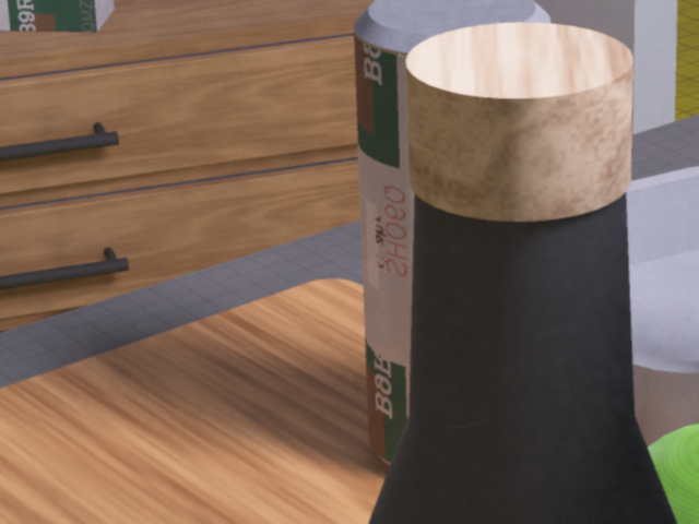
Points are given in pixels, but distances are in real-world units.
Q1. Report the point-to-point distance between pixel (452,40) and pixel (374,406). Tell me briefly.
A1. The distance is about 36.5 centimeters.

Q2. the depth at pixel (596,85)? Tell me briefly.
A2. It's 30.9 centimeters away.

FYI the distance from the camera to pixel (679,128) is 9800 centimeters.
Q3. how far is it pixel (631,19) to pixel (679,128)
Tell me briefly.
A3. Somewhere around 113.9 centimeters.

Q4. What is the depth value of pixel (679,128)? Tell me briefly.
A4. 9800 centimeters can't be right. It looks like about 93 centimeters.

